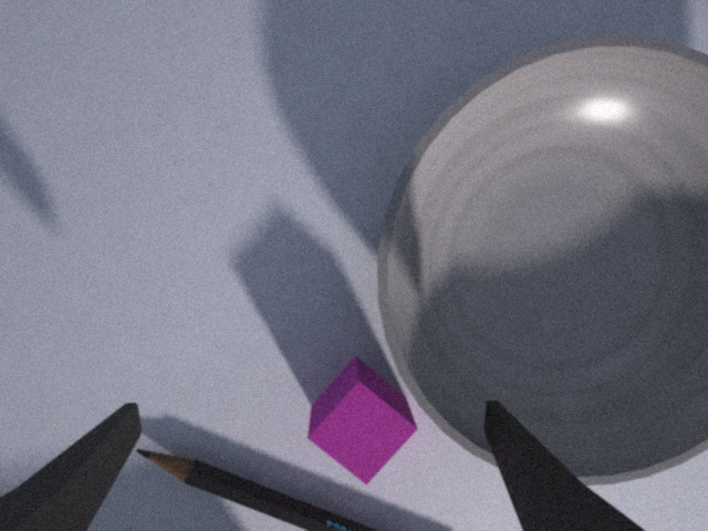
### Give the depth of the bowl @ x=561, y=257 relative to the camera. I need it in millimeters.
approximately 170 millimeters

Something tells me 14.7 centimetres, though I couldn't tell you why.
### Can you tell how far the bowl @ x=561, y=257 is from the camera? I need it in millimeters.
approximately 170 millimeters

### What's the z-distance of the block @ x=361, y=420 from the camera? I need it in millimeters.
approximately 152 millimeters

